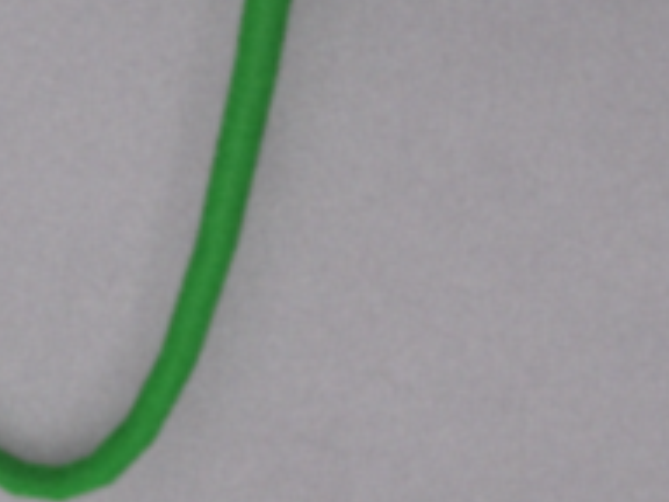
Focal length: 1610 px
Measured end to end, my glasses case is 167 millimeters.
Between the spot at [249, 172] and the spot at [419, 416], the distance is 37 millimeters.
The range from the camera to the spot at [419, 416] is 189 millimeters.
